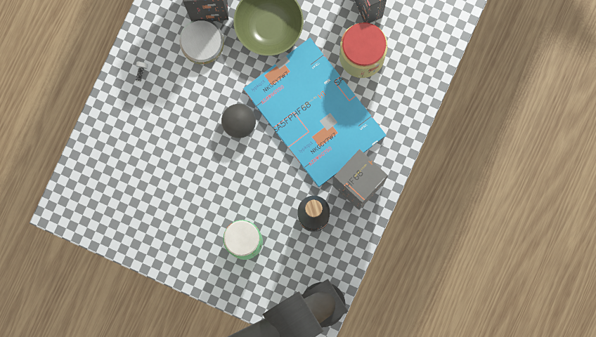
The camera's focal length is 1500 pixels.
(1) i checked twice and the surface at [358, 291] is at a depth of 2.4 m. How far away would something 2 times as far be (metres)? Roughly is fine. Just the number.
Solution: 4.8
